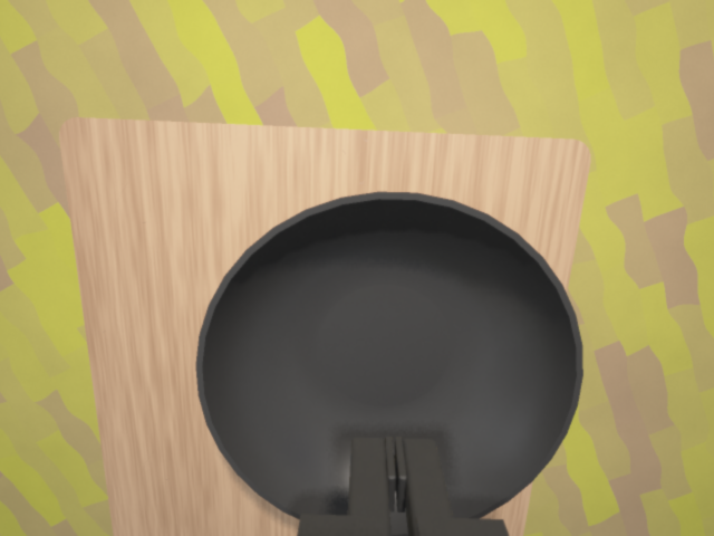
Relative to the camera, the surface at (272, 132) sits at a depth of 21 centimeters.
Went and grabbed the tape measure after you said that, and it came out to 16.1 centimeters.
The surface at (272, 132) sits 16.1 centimeters from the camera.
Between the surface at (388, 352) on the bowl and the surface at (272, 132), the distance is 9.9 centimeters.
